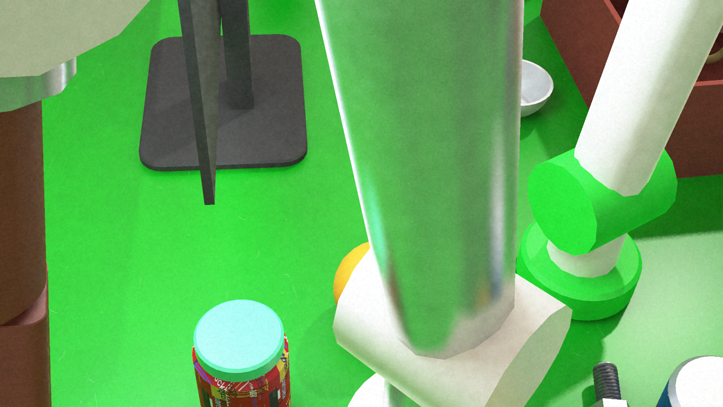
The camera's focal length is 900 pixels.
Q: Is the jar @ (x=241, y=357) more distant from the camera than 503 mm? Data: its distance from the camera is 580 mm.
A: Yes.
